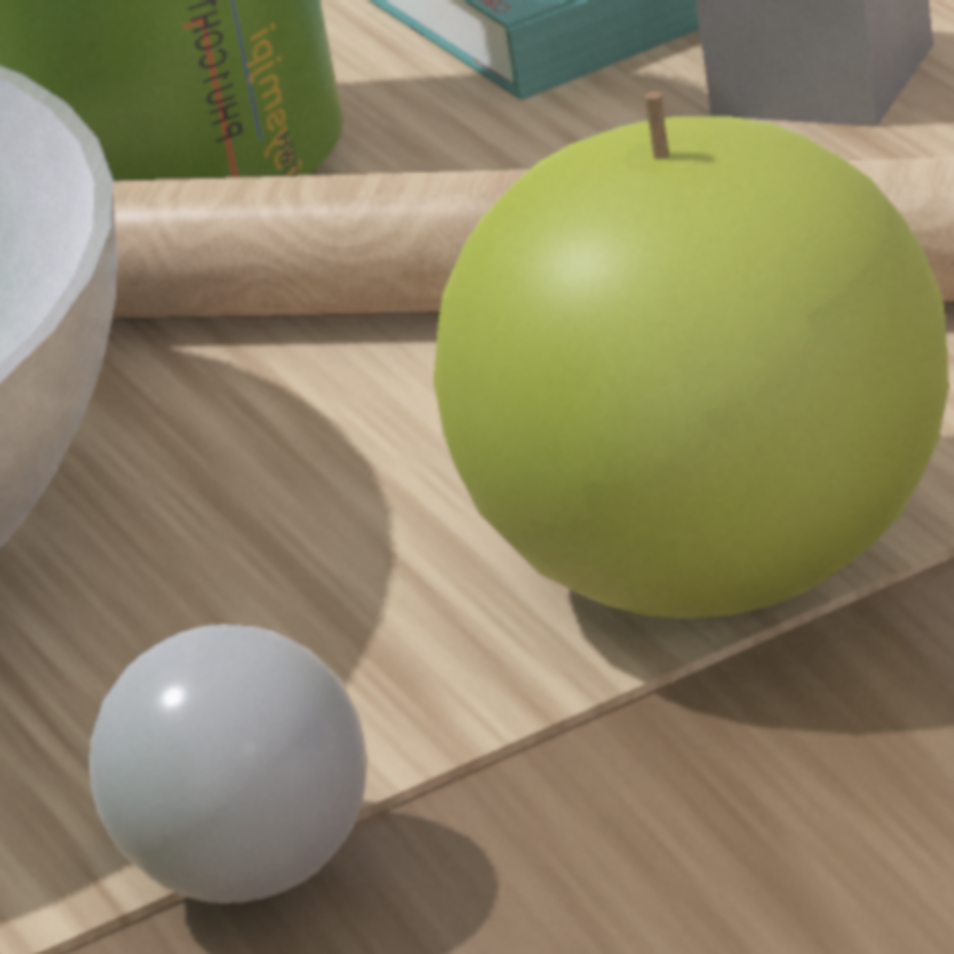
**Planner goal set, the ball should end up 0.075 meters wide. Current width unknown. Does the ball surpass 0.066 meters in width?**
nope

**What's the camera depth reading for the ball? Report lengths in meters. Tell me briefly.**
0.565 meters or so.

